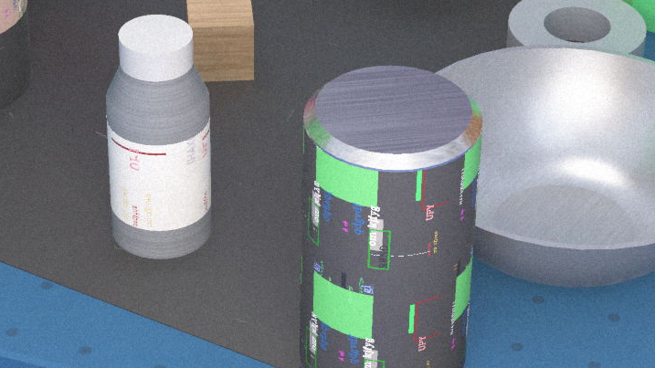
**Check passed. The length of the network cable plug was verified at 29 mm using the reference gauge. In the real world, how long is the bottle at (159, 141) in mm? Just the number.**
104

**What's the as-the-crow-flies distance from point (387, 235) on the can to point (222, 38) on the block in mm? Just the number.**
252

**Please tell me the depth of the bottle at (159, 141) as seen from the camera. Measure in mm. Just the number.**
906

